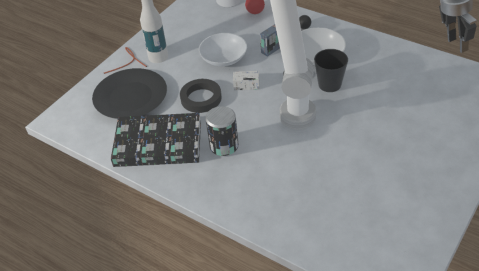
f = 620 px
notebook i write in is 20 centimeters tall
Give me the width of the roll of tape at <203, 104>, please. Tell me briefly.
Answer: Probably around 11 centimeters.
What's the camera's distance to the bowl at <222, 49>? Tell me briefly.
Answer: Roughly 186 centimeters from the viewpoint.
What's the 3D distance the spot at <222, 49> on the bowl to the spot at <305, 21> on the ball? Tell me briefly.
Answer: I get 26 centimeters.
